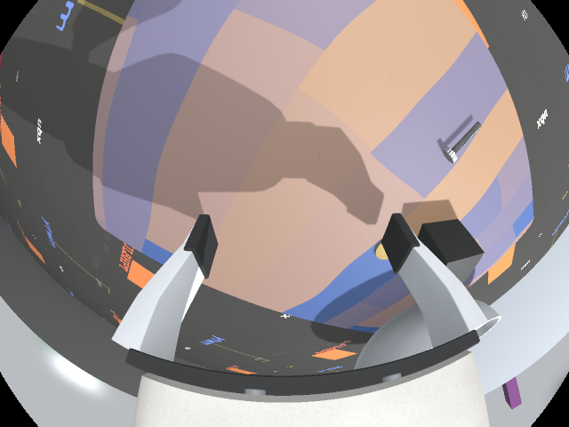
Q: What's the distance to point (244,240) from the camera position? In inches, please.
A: It's 5 inches away.
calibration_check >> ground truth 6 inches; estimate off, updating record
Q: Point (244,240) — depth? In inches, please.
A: No need to estimate: it's 6 inches.
